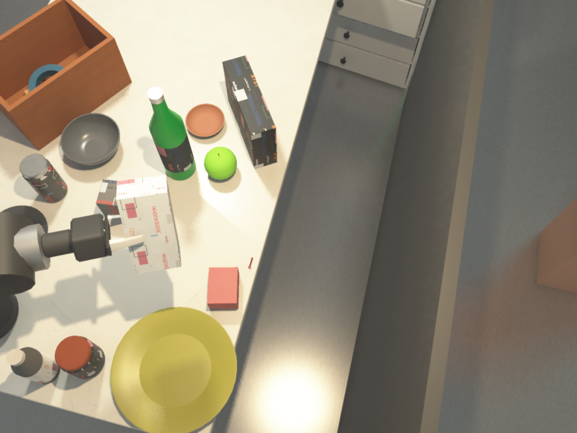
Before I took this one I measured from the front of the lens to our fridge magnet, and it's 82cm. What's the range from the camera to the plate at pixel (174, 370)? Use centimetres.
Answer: 119.5cm
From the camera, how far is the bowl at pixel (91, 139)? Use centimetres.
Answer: 143.2cm
